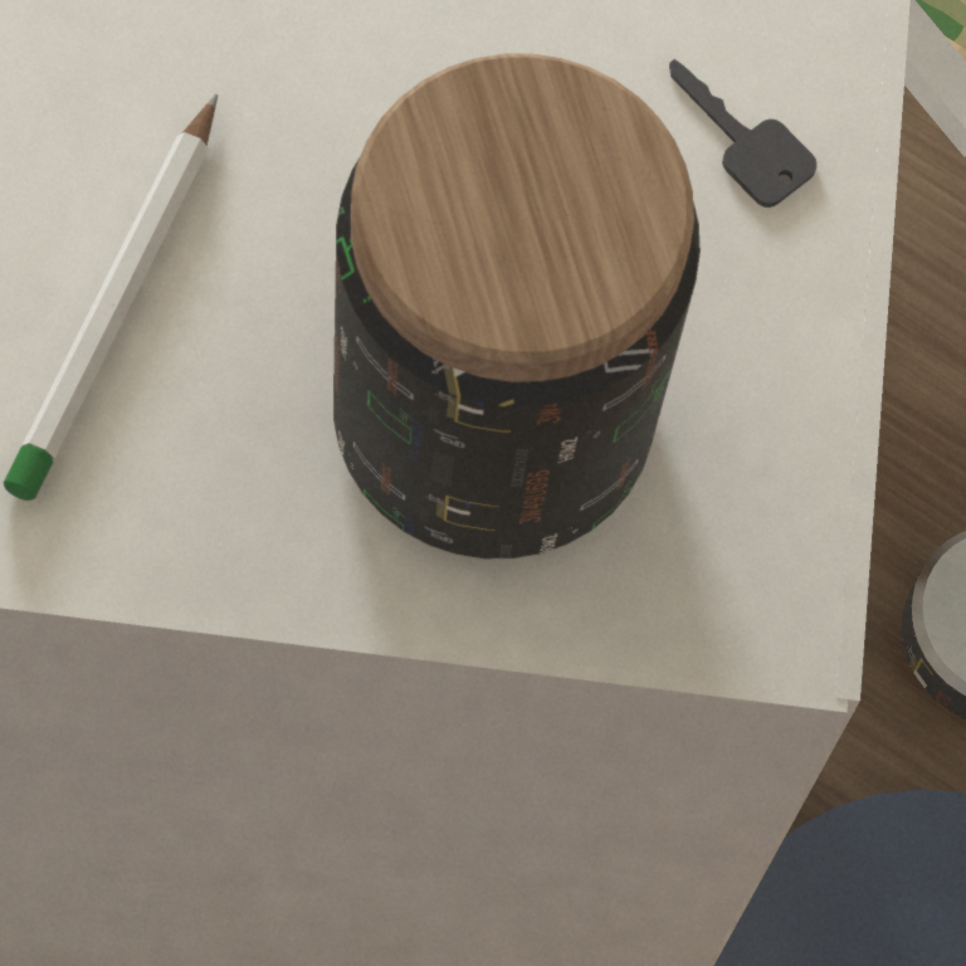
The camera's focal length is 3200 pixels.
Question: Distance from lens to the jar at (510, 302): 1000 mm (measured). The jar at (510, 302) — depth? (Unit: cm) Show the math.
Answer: Depth = 100.0 cm, as given
Answer: 100.0 cm
